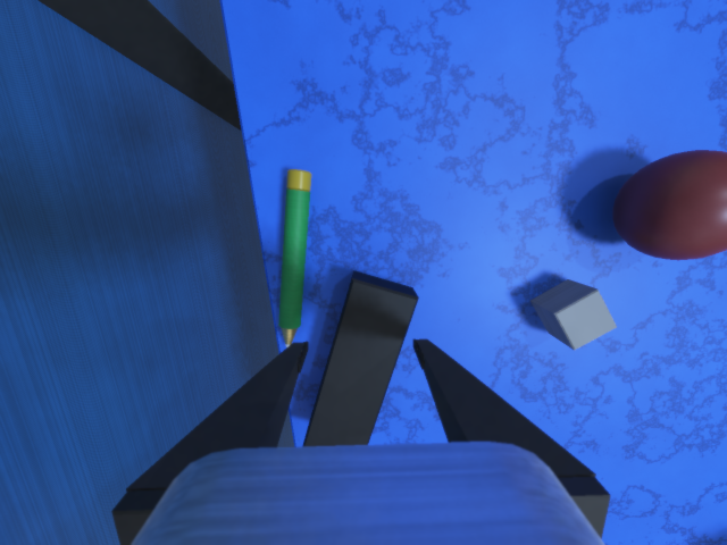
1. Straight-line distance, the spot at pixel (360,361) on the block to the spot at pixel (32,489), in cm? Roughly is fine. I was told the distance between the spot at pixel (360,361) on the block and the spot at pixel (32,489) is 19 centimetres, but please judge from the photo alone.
23 centimetres.
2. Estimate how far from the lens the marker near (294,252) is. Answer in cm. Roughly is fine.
18 centimetres.
